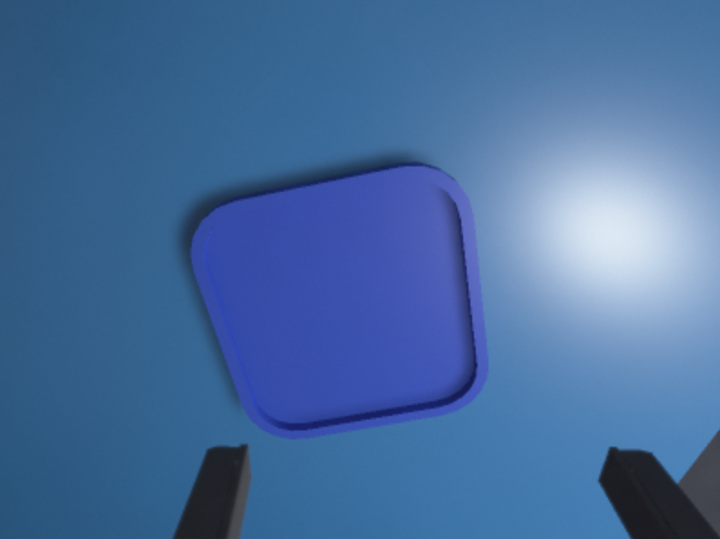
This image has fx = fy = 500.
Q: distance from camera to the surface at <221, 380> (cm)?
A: 33.4 cm
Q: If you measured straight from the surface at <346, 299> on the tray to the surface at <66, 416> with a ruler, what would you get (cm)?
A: 21.6 cm
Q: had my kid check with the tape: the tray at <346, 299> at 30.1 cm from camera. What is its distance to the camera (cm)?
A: 30.1 cm
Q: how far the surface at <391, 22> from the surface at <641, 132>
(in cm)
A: 14.5 cm
